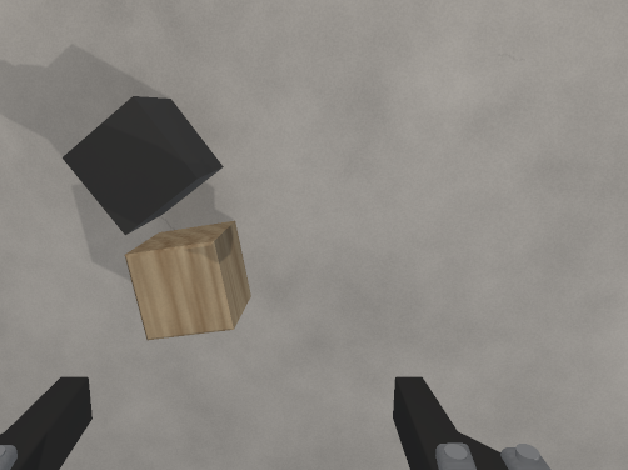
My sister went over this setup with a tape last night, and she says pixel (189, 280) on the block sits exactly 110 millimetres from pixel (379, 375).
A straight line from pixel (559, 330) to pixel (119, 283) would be 217 millimetres long.
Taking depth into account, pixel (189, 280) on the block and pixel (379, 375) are 110 millimetres apart.
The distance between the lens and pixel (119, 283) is 237 millimetres.
